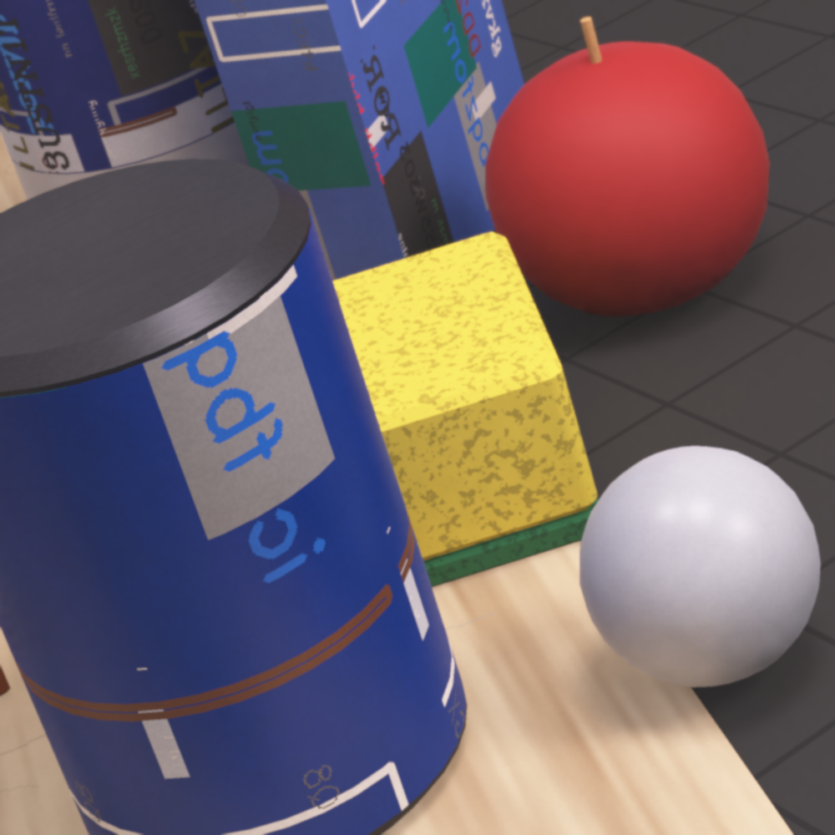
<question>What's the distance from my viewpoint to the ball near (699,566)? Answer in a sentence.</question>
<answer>I'd estimate 443 mm.</answer>
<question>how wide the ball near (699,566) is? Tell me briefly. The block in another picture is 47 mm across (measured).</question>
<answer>roughly 42 mm</answer>
